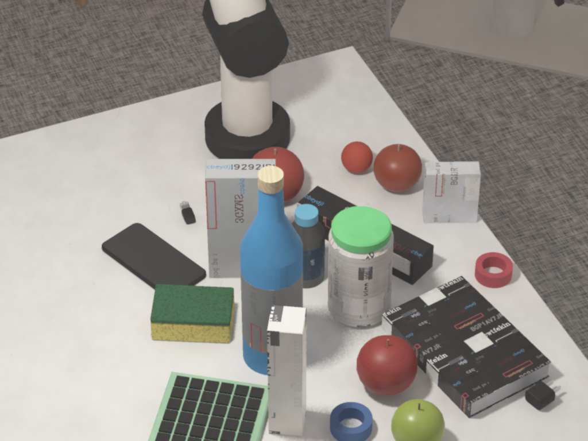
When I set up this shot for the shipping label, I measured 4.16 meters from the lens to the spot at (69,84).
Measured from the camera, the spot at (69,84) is 4.16 meters away.
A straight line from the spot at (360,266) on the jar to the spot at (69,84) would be 1.82 meters long.
